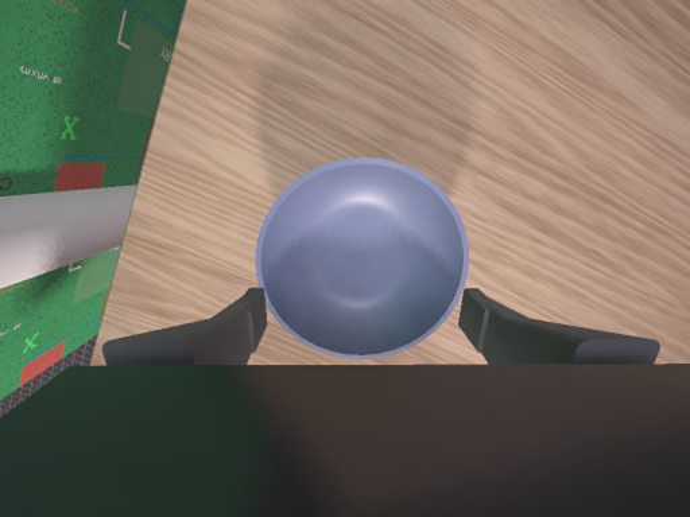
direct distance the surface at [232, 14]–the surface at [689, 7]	233 mm
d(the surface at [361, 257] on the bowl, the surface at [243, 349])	105 mm
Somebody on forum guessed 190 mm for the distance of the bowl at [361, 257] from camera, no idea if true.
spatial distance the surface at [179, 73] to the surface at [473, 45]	158 mm
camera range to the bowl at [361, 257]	181 mm
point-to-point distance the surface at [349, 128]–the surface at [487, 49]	82 mm
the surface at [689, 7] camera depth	144 mm
